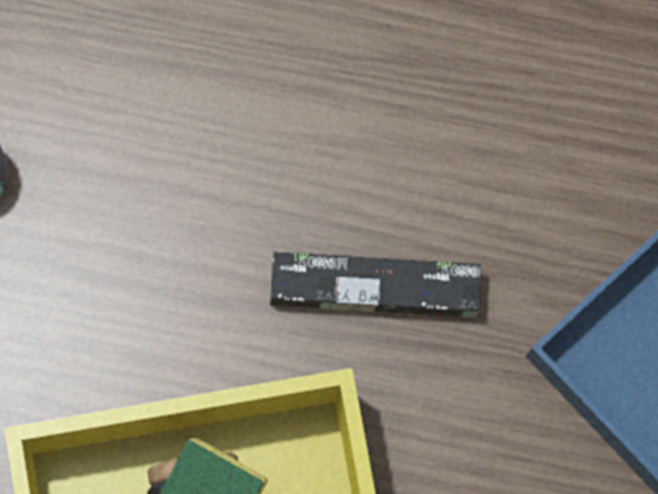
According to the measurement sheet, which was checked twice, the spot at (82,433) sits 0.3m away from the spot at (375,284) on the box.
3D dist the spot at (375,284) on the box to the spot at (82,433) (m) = 0.3
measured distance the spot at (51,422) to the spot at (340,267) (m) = 0.31
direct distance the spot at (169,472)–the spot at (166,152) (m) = 0.32
